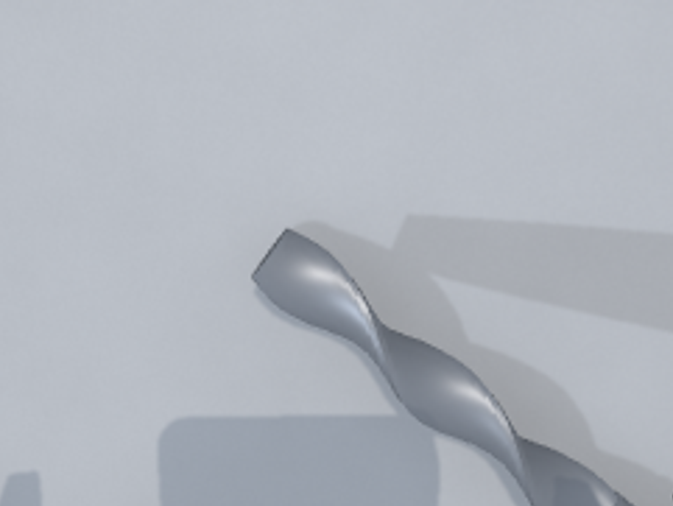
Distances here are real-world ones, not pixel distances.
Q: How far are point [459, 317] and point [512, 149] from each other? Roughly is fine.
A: They're about 3cm apart.
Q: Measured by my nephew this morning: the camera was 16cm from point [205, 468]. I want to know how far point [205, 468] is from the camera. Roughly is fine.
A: That's given as 16cm.
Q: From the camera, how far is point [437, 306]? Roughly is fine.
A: Depth: 15cm.
